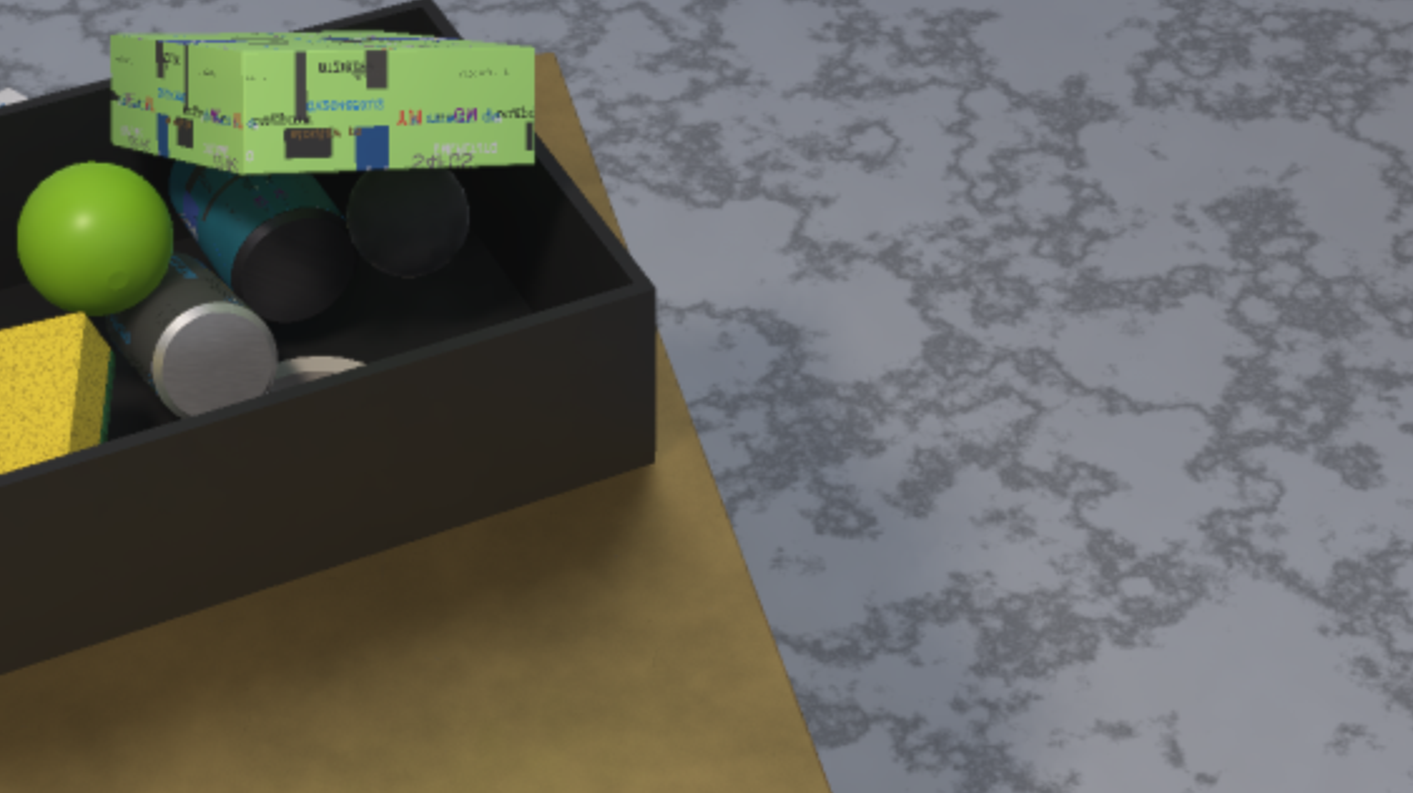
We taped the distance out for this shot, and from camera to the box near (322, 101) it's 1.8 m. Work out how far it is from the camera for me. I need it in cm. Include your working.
Distance from the camera = 180.0 cm (as stated)
There's nothing to calculate: the depth is 180.0 cm.
